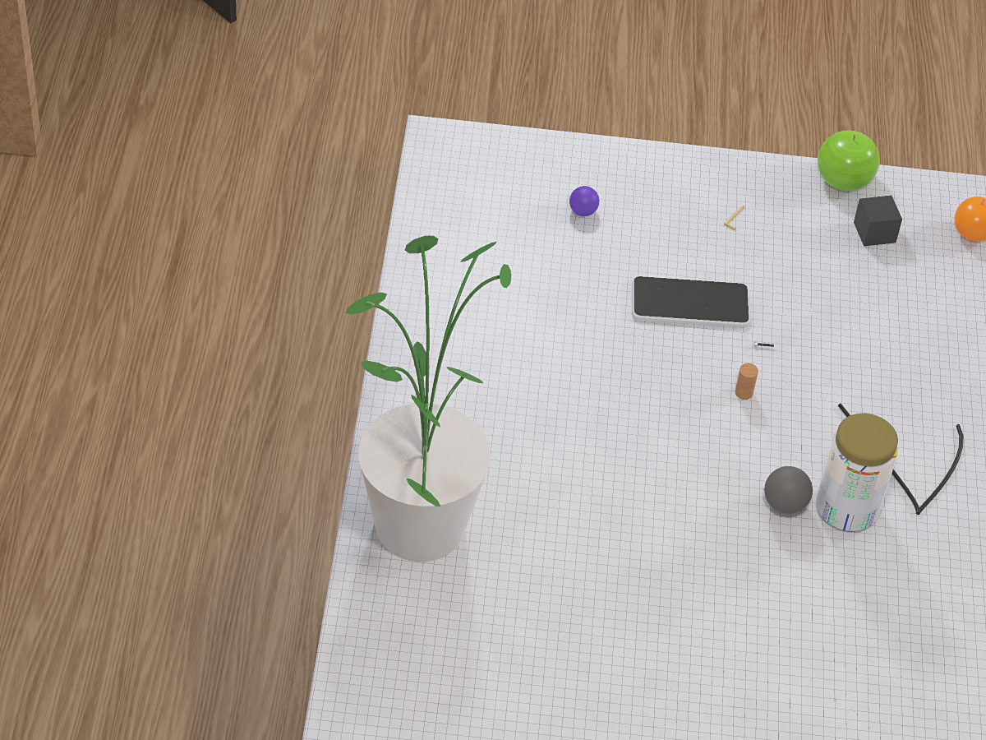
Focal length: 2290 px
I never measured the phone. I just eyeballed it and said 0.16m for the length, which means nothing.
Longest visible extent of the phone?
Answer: 0.15m or so.
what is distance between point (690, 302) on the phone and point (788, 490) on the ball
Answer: I get 0.35m.
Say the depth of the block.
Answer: The camera is 2.98m from the block.
